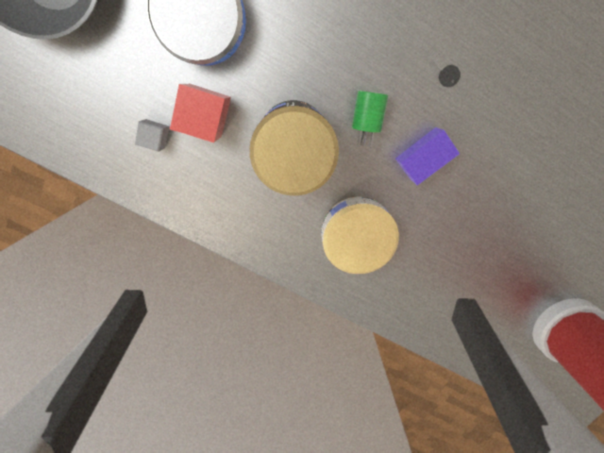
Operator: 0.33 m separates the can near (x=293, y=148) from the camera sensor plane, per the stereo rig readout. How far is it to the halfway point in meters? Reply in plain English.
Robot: It works out to 0.165 m.
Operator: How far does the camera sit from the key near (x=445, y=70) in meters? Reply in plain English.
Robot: The key near (x=445, y=70) is at a depth of 0.416 m.
